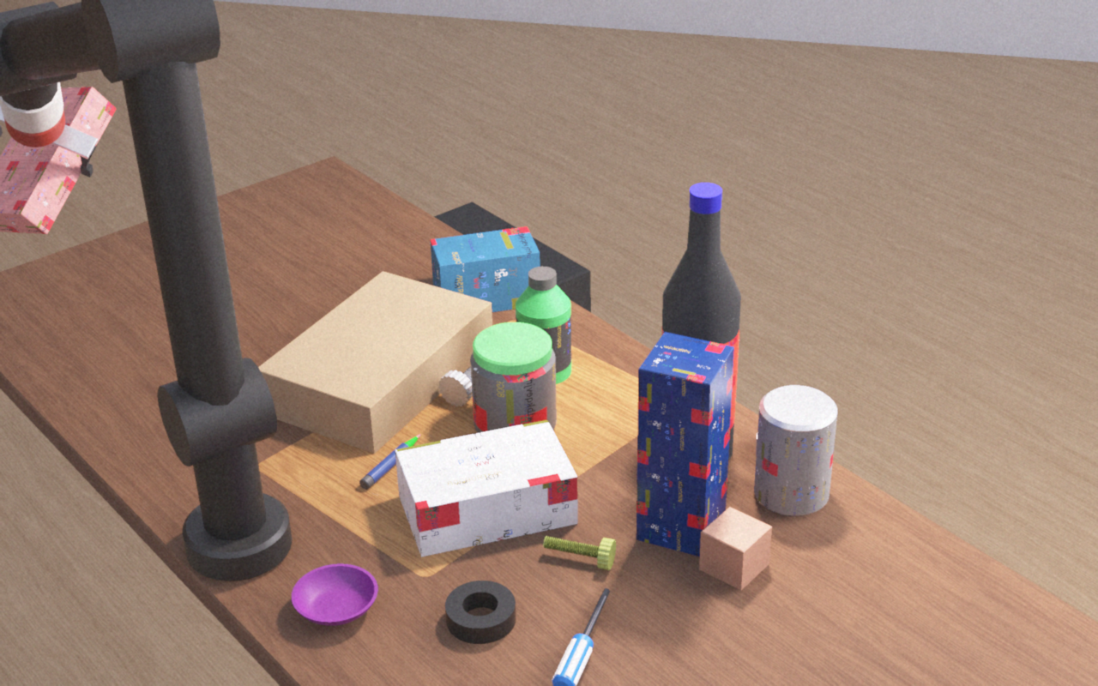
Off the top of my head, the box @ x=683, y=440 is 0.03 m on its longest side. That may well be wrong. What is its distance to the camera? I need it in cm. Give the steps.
Physical span: about 20.9 cm
Edges: (676, 549), (687, 337)
Span in pixels = sqrt((687 - 676)^2 + (549 - 337)^2) = 212 px
Focal length: about 1570 px
Depth = focal length * physical span / span in pixels = 1570 * 20.9 / 212 = 154.8 cm
